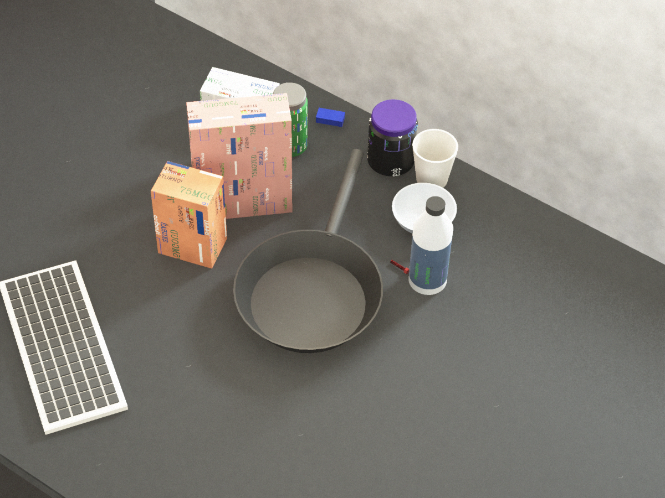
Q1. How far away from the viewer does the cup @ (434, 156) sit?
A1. about 8.7 feet

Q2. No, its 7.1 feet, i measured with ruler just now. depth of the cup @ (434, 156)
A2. 7.1 feet

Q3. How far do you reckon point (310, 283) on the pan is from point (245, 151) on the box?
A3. about 0.6 feet

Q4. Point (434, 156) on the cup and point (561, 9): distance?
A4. about 1 foot

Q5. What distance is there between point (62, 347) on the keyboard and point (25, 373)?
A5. about 0.2 feet

